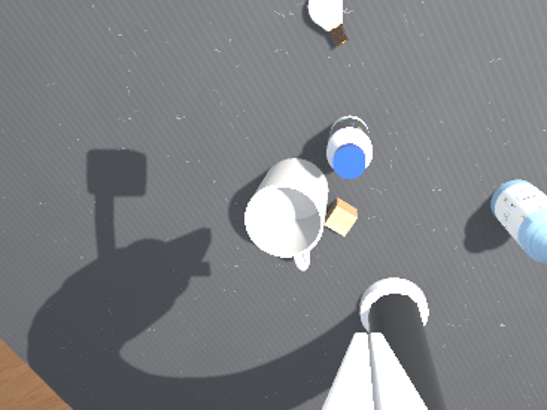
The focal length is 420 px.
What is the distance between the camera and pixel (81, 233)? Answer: approximately 592 mm
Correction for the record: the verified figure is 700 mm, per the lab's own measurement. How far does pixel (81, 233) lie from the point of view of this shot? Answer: 700 mm
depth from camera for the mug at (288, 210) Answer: approximately 622 mm
